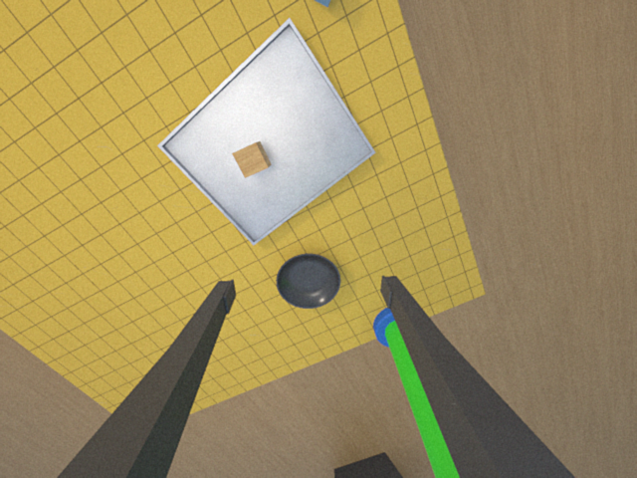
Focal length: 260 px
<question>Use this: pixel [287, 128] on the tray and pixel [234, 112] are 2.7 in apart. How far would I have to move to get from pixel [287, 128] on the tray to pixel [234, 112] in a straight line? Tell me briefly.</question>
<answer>Using the given value, 2.7 in.</answer>
